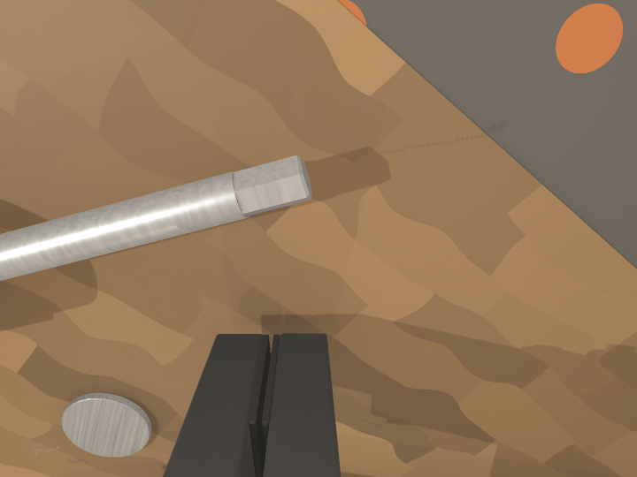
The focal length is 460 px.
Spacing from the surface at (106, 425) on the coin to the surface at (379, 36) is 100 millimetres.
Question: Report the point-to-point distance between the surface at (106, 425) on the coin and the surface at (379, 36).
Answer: 100 millimetres.

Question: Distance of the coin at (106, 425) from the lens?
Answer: About 106 millimetres.

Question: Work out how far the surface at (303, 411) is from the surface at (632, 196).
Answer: About 68 millimetres.

